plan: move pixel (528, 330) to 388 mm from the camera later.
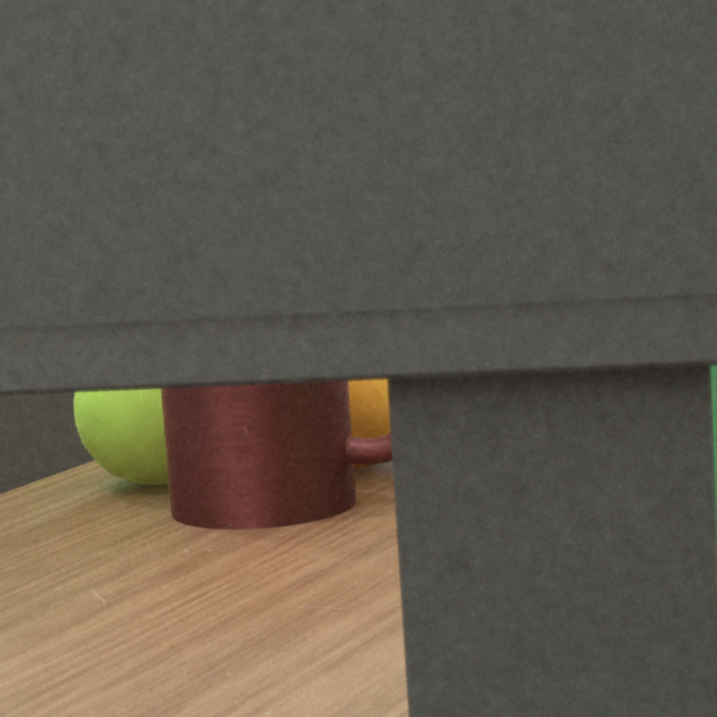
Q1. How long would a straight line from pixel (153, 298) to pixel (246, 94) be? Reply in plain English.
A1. It comes to 38 mm.

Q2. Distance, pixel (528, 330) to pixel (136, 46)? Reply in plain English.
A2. That's roughly 80 mm.

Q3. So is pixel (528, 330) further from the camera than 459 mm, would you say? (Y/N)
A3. N

